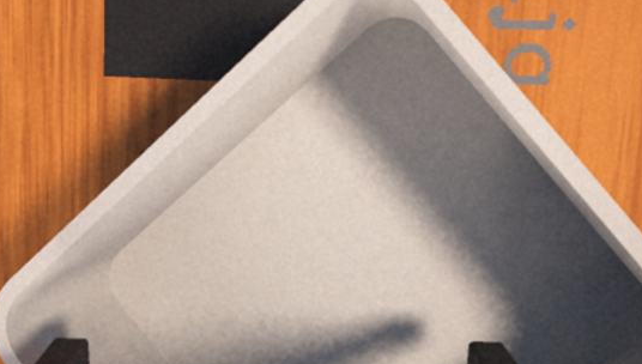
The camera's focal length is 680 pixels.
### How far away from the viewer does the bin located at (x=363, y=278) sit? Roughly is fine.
Roughly 21 centimetres

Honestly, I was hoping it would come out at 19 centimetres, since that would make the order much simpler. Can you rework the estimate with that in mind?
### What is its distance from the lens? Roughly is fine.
Roughly 21 centimetres

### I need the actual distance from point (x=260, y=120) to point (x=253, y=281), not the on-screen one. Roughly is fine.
Roughly 5 centimetres

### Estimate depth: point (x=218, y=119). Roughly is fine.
Roughly 17 centimetres

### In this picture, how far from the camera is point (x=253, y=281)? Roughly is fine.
Roughly 22 centimetres

